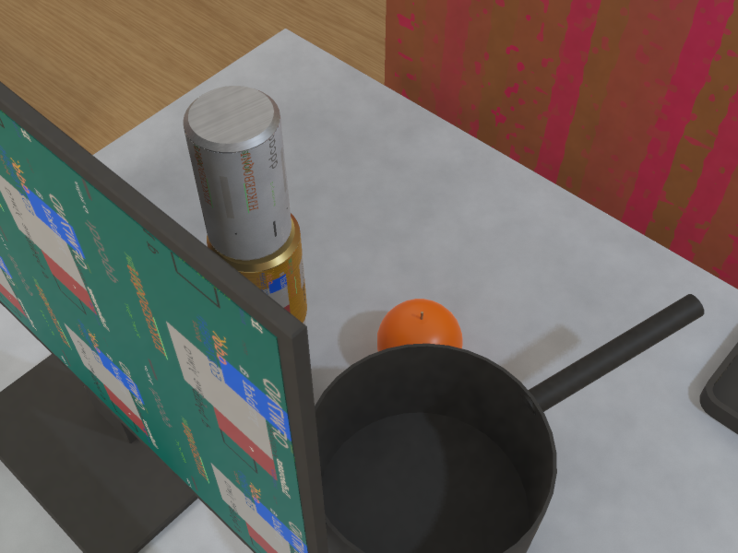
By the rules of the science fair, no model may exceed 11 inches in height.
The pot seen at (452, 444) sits 32.2 inches from the camera.
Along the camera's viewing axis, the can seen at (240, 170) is 23.4 inches out.
